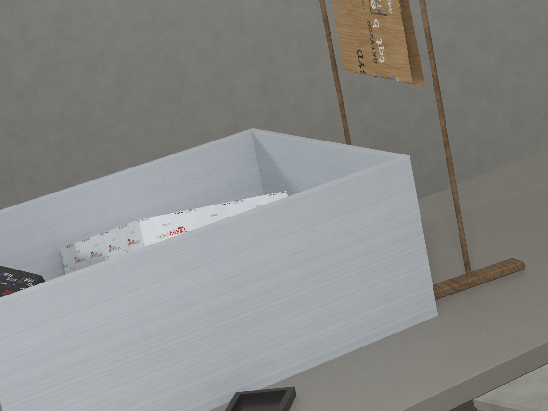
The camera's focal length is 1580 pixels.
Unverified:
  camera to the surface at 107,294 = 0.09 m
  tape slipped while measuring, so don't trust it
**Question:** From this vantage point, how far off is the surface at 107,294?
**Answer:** 1.82 m

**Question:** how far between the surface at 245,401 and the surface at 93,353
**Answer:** 0.21 m

